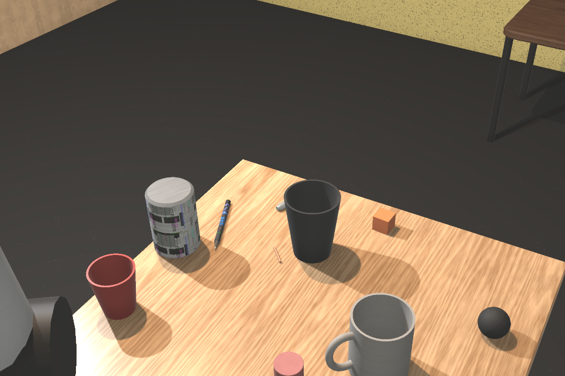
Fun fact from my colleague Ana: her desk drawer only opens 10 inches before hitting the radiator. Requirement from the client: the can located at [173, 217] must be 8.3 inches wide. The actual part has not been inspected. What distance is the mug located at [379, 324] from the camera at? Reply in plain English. The depth of the mug located at [379, 324] is 35.6 inches.
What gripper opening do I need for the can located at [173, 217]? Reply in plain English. Measured across, the can located at [173, 217] comes to 2.8 inches.
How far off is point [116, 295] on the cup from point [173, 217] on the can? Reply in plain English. Taking depth into account, point [173, 217] on the can and point [116, 295] on the cup are 5.8 inches apart.
